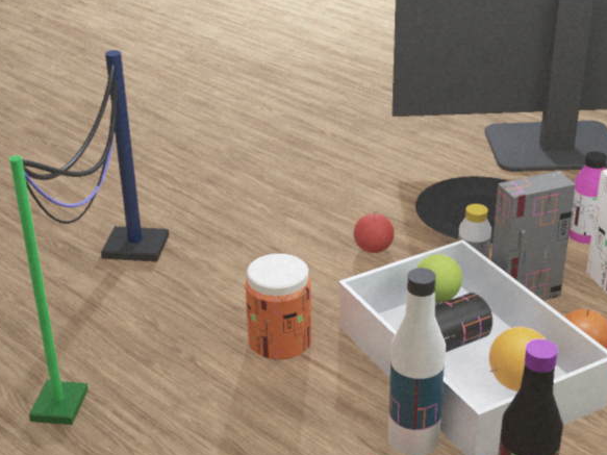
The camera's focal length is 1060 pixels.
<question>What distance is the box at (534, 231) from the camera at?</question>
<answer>approximately 141 cm</answer>
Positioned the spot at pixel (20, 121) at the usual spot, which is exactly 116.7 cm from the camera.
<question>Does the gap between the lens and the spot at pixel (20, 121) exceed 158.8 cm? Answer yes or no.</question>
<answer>no</answer>
